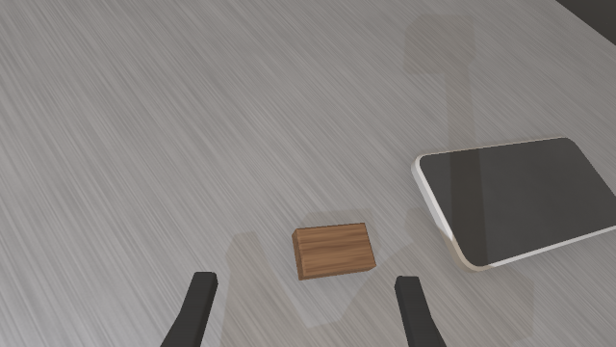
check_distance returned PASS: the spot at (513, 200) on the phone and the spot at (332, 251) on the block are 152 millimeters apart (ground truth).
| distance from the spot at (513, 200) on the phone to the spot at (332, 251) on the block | 152 millimeters |
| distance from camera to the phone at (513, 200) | 238 millimeters |
